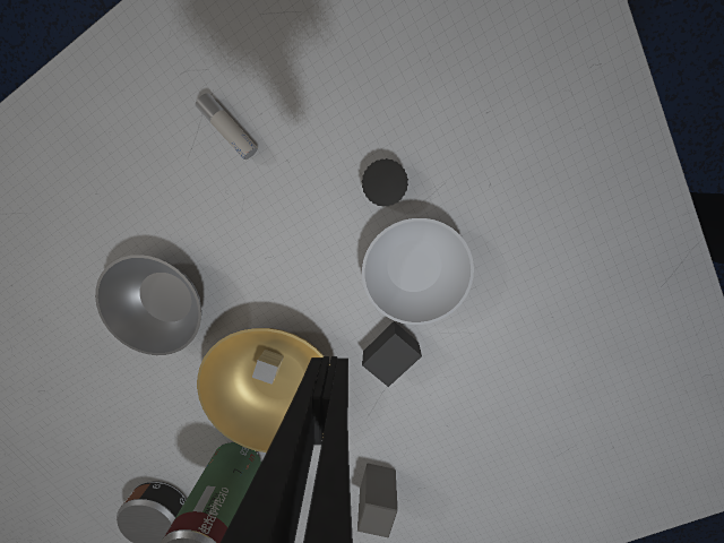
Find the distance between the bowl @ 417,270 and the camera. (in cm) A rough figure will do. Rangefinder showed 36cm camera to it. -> 36
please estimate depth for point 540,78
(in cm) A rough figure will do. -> 31
